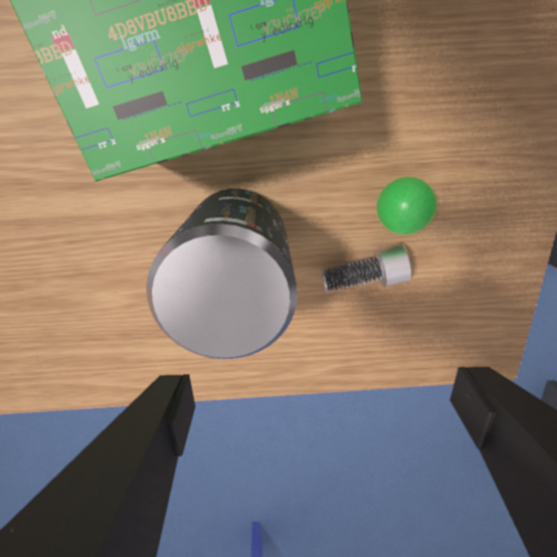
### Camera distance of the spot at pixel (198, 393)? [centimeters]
32.9

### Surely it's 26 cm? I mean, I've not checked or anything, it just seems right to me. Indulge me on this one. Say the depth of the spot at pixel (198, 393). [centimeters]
32.9

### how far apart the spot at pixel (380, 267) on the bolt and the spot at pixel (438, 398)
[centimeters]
141

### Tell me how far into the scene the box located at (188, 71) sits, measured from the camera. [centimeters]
14.3

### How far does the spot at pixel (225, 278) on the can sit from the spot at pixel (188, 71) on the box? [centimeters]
8.8

